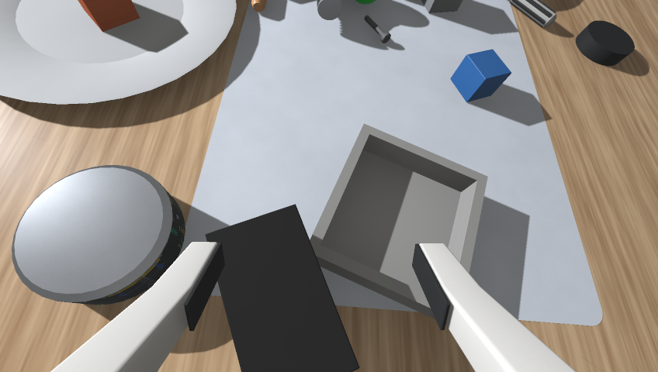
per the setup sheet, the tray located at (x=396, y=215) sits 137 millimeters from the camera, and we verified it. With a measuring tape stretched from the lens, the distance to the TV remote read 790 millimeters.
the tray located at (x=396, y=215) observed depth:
137 millimeters
